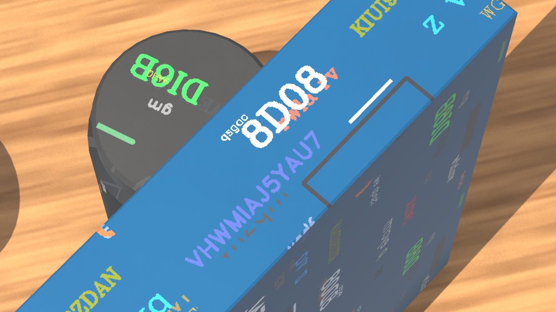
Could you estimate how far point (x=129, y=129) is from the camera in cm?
Around 72.5cm

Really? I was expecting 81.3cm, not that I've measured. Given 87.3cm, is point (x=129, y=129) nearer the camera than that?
Yes

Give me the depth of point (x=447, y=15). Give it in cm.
Around 57.9cm

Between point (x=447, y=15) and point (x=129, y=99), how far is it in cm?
Around 19.3cm

